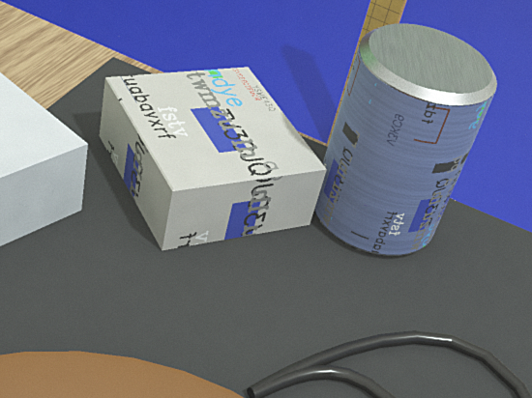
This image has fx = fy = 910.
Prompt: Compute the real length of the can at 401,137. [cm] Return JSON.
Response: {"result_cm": 12.6}

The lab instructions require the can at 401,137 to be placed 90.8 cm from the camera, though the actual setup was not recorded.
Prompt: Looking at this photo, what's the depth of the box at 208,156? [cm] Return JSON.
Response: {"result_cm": 47.5}

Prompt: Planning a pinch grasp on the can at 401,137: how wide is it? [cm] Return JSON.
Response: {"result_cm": 7}

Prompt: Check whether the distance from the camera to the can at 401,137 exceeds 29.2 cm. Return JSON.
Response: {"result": true}

